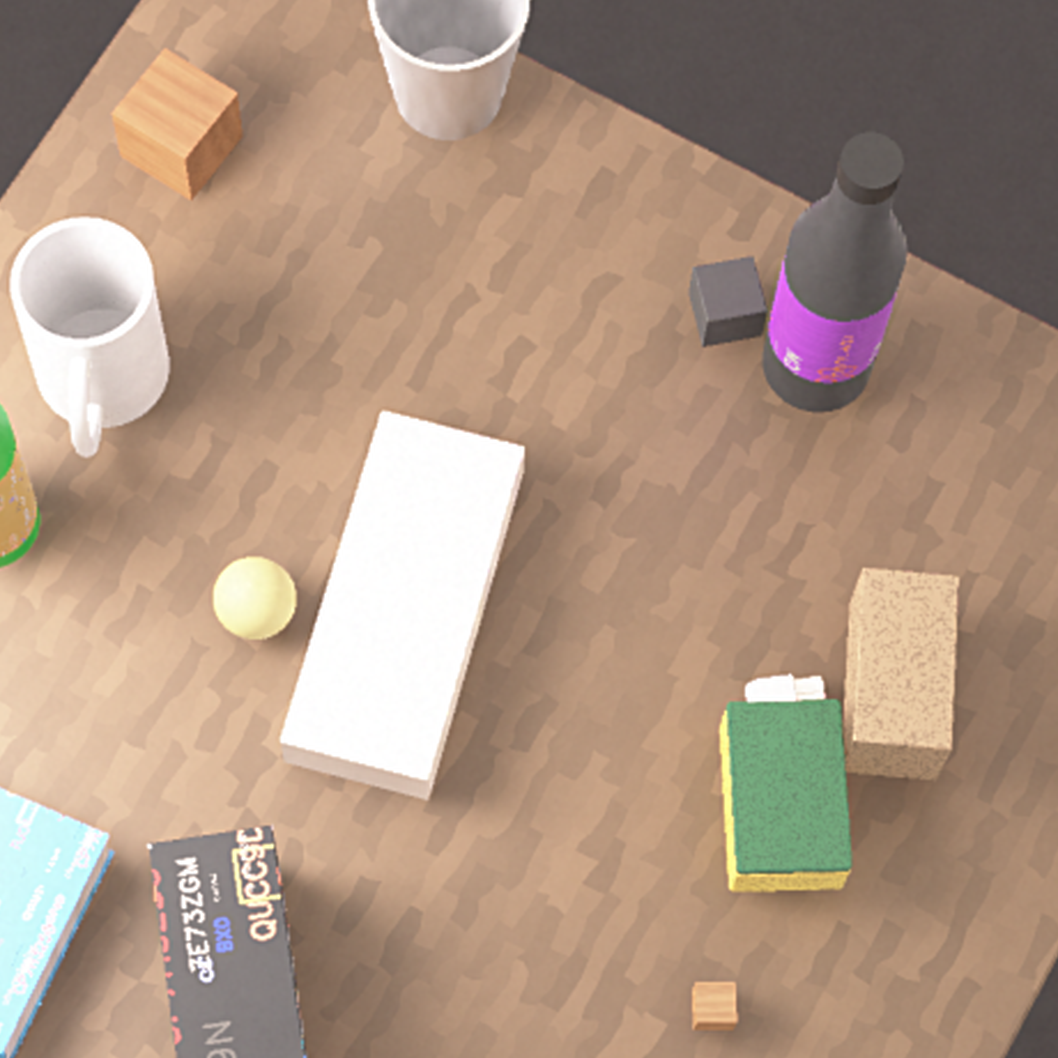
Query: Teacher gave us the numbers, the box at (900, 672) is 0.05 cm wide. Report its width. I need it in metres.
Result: About 0.05 metres, going by the photo. Is 0.05 cm a typo?
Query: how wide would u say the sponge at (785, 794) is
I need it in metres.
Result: About 0.06 metres.
